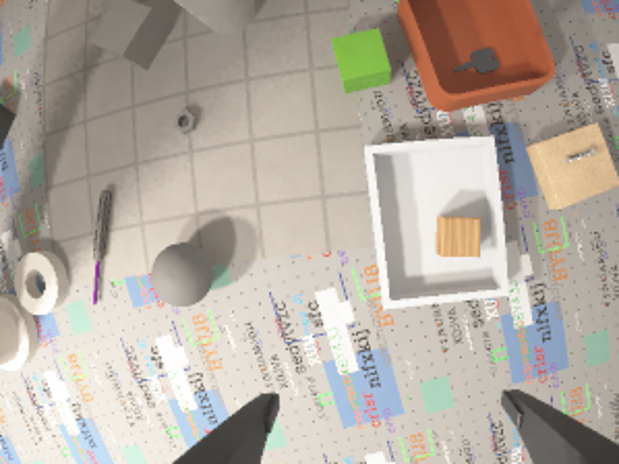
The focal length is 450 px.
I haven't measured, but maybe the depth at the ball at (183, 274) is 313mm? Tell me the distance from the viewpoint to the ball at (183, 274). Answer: 360mm
